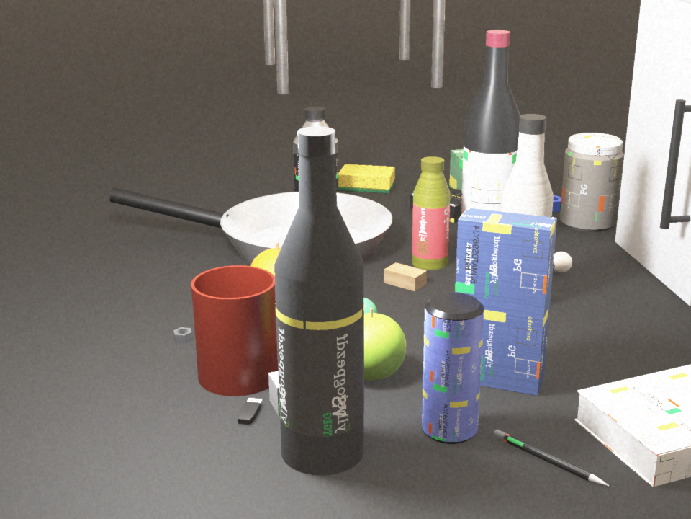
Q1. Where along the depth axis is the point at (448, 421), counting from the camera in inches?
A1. 34.1 in

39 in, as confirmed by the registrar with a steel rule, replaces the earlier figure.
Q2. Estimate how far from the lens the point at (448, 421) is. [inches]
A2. 39 in

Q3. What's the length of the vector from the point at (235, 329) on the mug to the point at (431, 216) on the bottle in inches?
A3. 17.7 in

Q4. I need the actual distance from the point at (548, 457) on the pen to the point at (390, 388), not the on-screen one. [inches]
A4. 8.6 in

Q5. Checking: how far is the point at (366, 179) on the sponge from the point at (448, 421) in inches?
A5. 33.8 in

